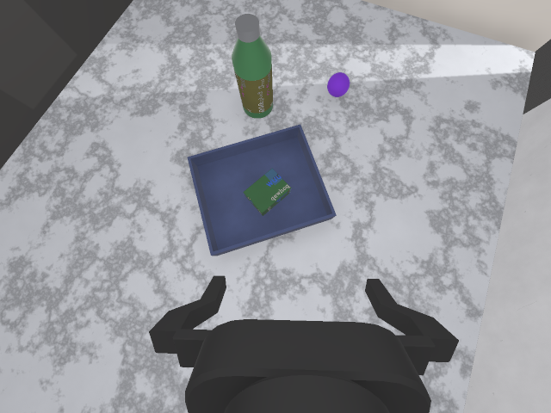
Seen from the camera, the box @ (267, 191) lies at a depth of 341 millimeters.
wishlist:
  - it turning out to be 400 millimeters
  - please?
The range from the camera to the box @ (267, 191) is 341 millimeters.
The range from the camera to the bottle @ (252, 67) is 299 millimeters.
